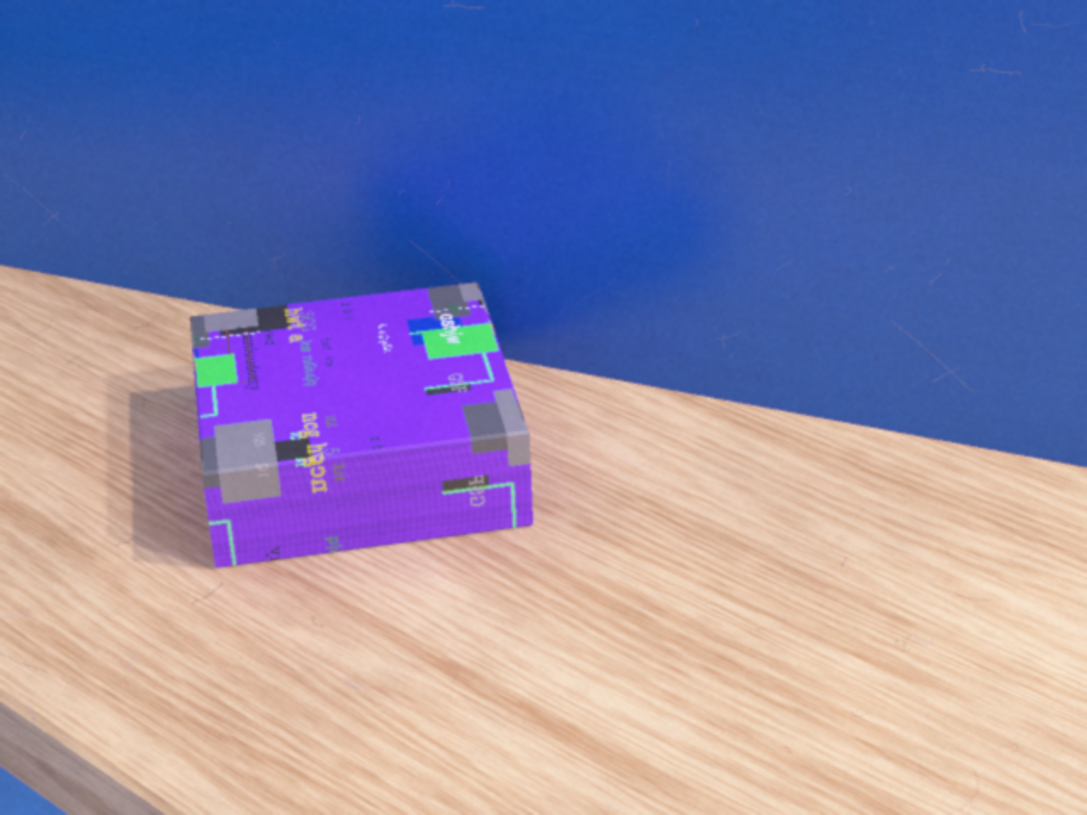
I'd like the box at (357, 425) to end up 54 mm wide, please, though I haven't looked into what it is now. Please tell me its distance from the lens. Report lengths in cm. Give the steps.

True size ≈ 8.8 cm
Edges: (200, 442), (518, 404)
Apparent size = √((518 − 200)² + (442 − 404)²) = 320 px
Focal length ≈ 2010 px
Depth = focal length × true size / apparent size = 2010 × 8.8 / 320 = 55.3 cm
